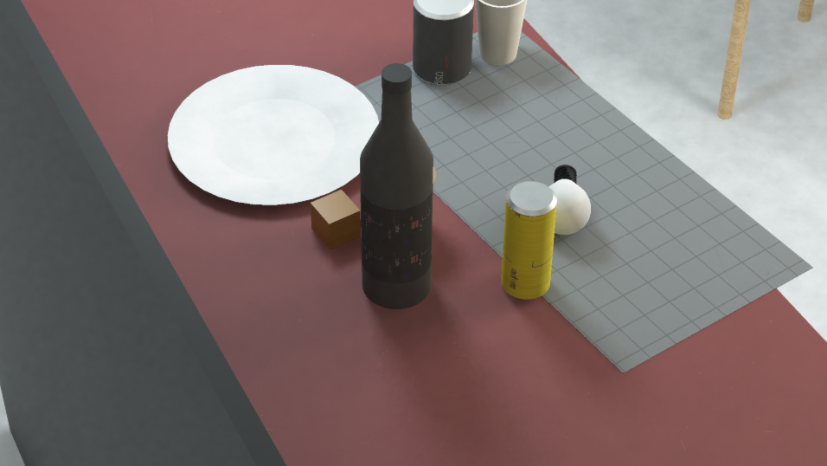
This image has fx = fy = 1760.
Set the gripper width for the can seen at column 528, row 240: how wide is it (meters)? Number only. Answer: 0.05
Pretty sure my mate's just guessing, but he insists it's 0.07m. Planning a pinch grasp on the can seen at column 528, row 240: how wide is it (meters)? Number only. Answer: 0.05
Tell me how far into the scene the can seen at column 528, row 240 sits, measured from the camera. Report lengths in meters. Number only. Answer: 1.85
